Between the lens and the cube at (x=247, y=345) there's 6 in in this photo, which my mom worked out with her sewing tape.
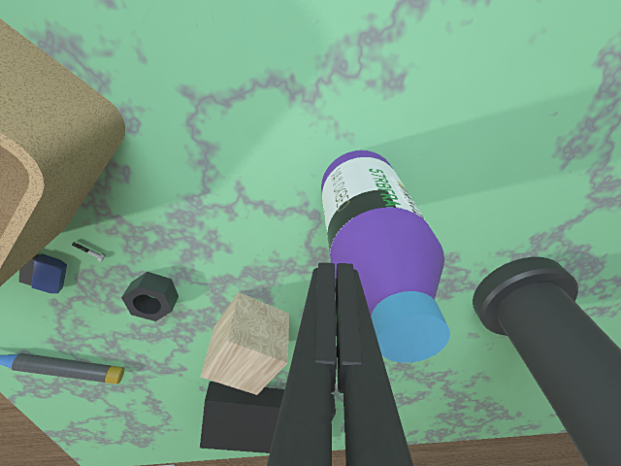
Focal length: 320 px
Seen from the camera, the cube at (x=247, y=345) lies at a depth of 6 in.
